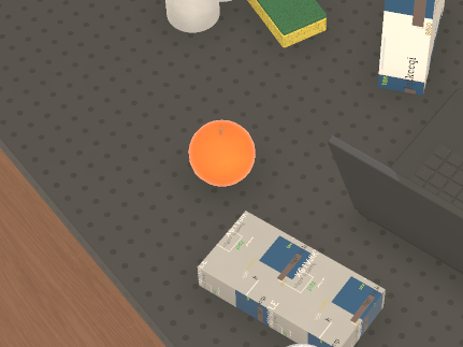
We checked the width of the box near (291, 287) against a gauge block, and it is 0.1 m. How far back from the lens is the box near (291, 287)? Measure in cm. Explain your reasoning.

Actual size = 10.0 cm (from the question)
Endpoints: (268, 324), (312, 248)
Size in the image = √((312 − 268)² + (324 − 248)²) = 88 px
Focal length ≈ 1460 px
Distance = focal length × actual size / size in the image = 1460 × 10.0 / 88 = 165.9 cm
